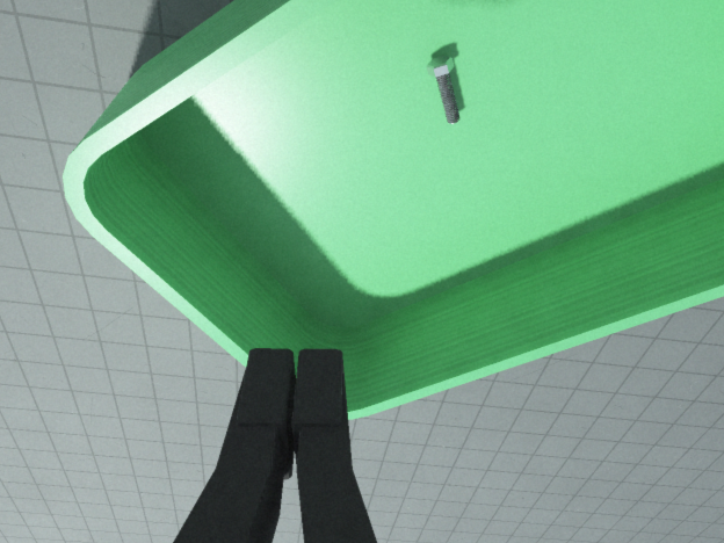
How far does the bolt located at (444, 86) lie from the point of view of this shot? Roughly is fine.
approximately 15 centimeters

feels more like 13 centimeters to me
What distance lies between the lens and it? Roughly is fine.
approximately 15 centimeters

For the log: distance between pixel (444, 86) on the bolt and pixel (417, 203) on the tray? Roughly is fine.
approximately 4 centimeters

